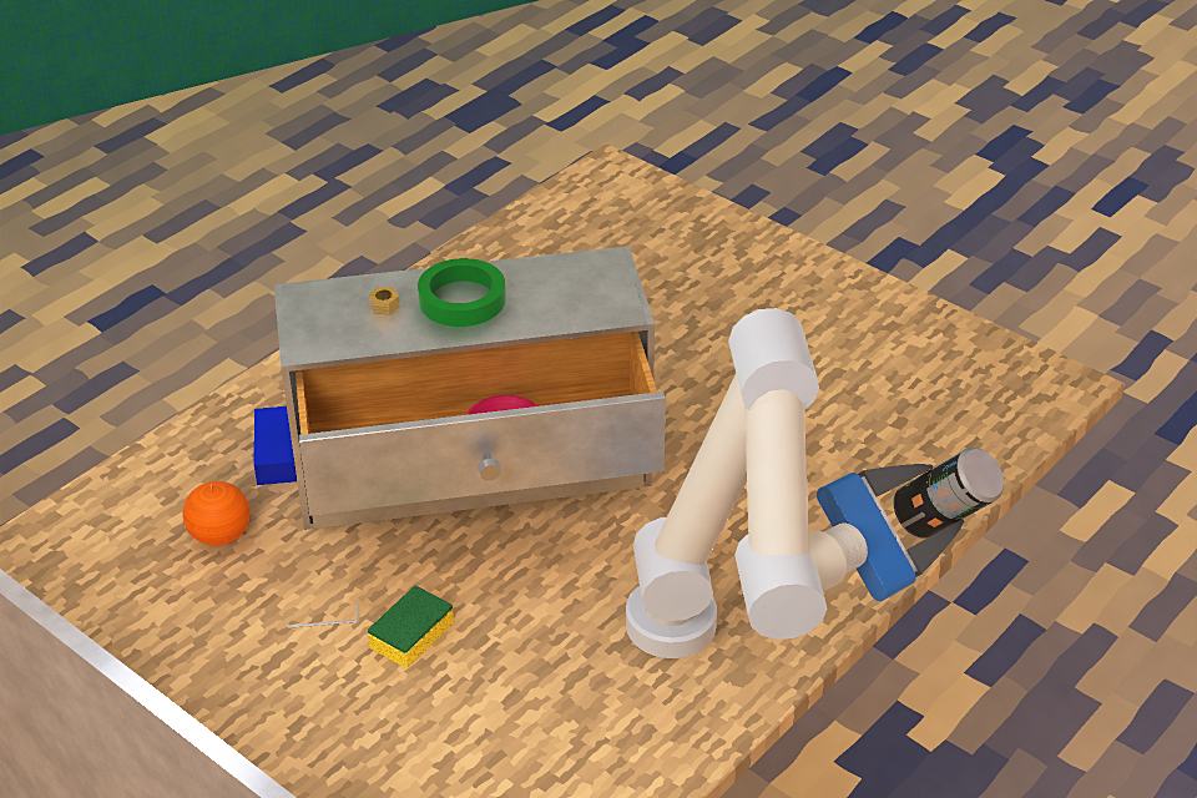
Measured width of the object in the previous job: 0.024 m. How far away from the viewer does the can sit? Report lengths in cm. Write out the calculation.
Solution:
Actual span ≈ 6.3 cm
Opposite edges: (934, 468), (962, 517)
Span in the image = √((962 − 934)² + (517 − 468)²) = 56 px
Focal length ≈ 1900 px
Depth = focal length × actual span ÷ span in the image = 1900 × 6.3 ÷ 56 = 213.8 cm
